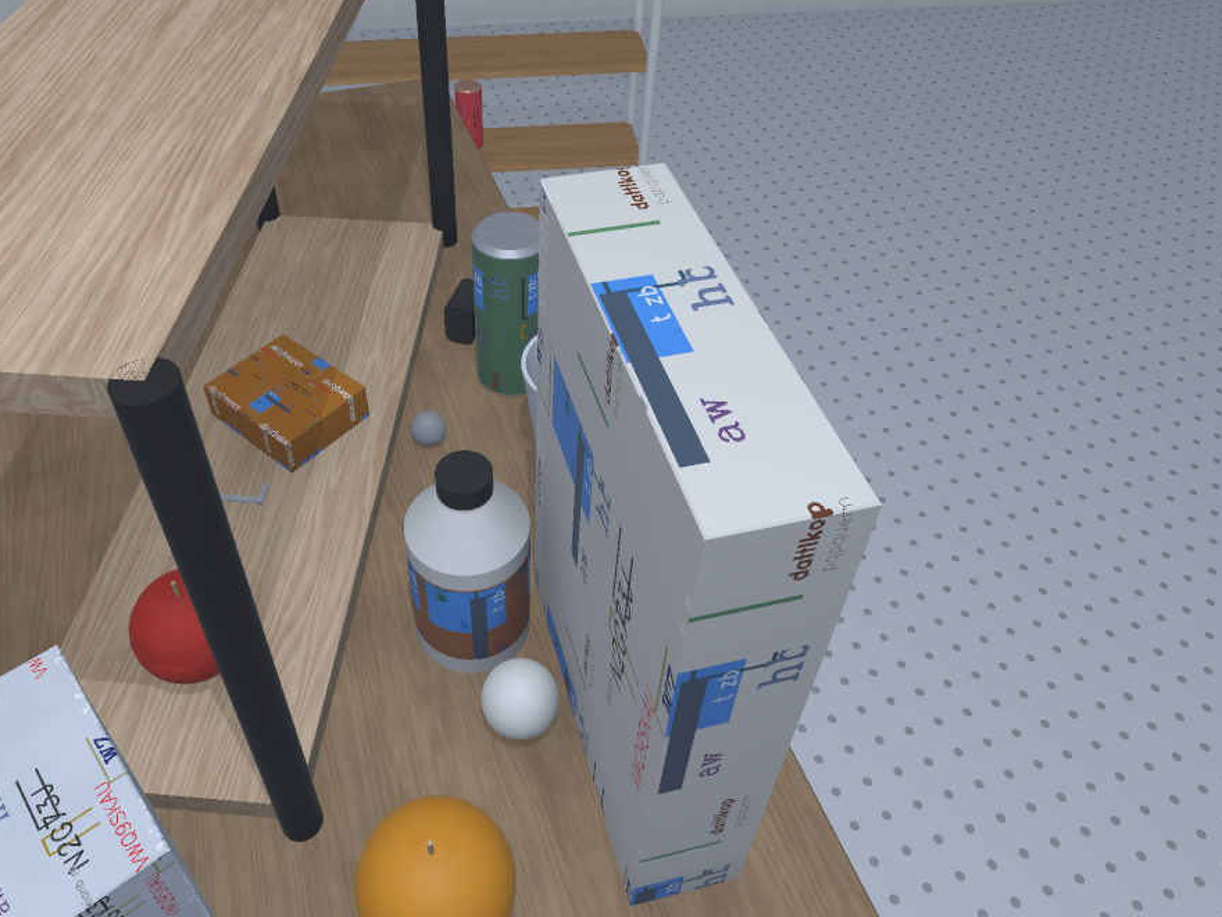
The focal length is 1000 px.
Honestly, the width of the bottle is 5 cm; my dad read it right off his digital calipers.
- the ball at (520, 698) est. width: 3 cm
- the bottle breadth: 5 cm
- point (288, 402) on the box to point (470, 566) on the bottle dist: 17 cm
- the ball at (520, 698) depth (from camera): 41 cm
